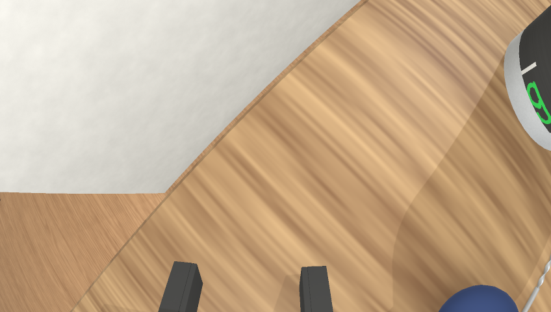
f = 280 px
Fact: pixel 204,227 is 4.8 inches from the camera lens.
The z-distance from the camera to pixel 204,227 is 4.8 inches.
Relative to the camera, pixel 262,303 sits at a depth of 4.5 inches.
